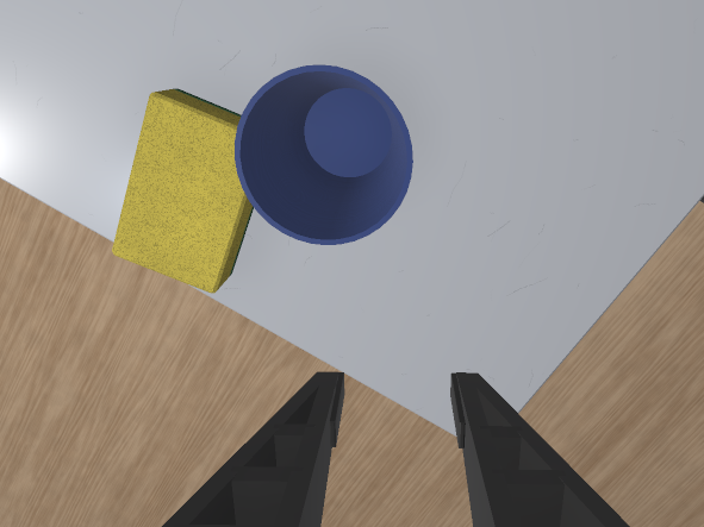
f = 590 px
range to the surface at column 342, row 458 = 61.2 inches
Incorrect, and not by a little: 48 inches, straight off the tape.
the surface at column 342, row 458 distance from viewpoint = 48 inches
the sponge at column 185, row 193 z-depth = 11.8 inches
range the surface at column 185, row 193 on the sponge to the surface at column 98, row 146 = 2.6 inches
